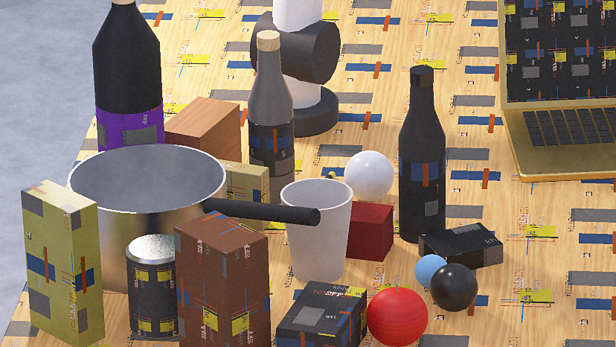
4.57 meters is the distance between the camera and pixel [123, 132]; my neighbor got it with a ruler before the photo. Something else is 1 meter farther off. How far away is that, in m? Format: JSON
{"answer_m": 5.57}
